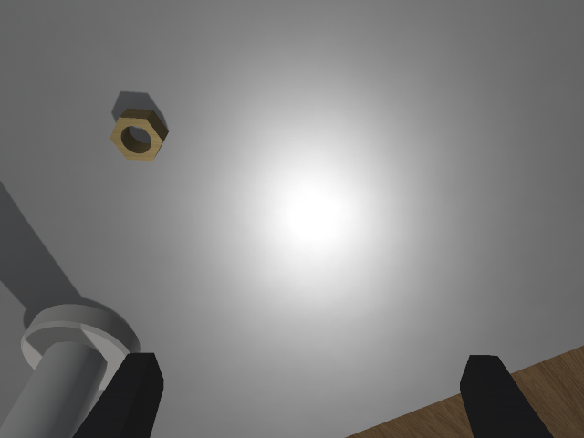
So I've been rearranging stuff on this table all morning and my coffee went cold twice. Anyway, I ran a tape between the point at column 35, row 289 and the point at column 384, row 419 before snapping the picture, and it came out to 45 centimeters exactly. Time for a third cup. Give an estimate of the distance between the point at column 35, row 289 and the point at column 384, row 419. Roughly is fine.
45 centimeters
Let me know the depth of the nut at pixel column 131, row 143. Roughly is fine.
32 centimeters
